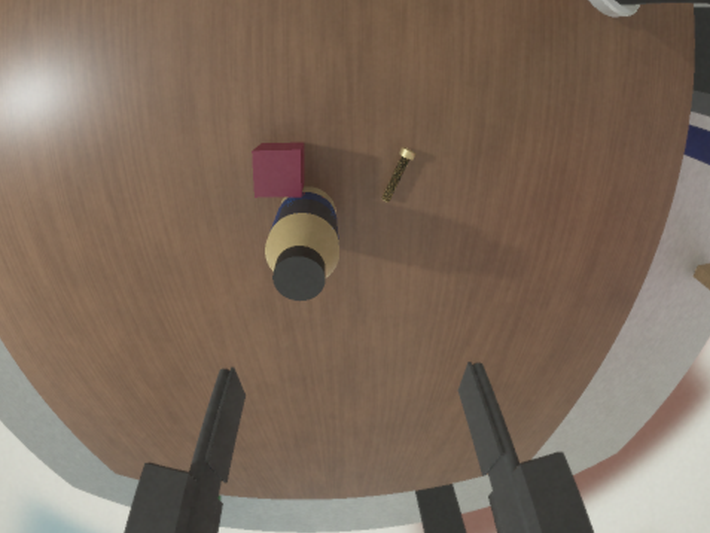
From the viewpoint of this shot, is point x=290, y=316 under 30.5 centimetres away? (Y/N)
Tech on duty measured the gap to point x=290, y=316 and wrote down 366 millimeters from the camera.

N

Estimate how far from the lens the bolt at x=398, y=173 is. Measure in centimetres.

28 centimetres

